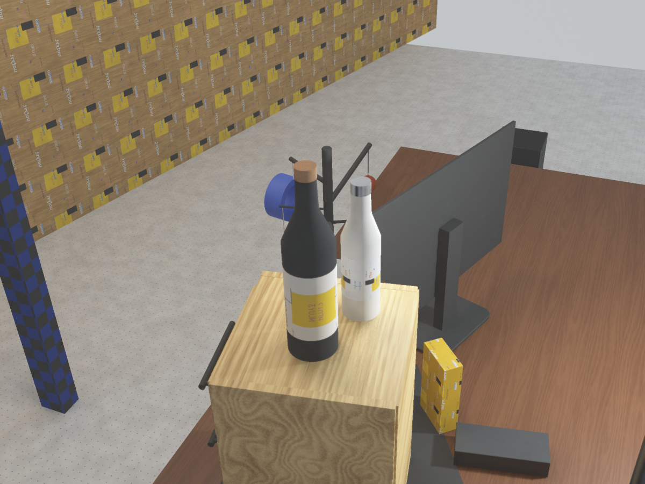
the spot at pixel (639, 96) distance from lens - 4838 millimeters
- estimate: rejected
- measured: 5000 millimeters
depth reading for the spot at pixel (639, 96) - 5000 millimeters
